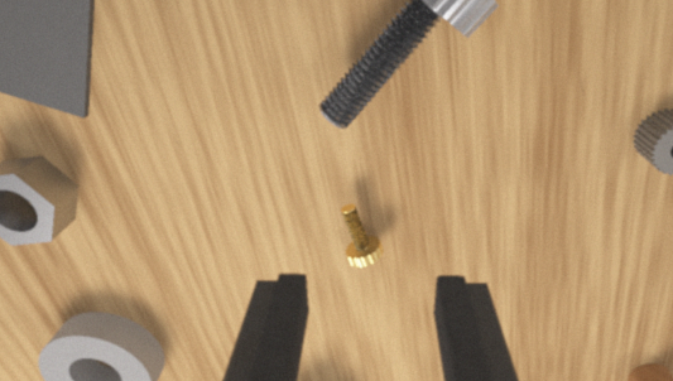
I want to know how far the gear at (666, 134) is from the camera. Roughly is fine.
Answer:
Roughly 7 inches from the viewpoint.
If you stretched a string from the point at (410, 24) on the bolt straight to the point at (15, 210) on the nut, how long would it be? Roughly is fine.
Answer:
Somewhere around 9 inches.
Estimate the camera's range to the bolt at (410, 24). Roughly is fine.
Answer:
That's 7 inches.
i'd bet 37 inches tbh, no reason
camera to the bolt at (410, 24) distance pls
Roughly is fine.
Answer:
Roughly 7 inches from the viewpoint.
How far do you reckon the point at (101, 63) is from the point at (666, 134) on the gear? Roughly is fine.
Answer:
I get 10 inches.
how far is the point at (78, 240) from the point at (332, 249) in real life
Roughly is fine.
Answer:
About 6 inches, straight-line.
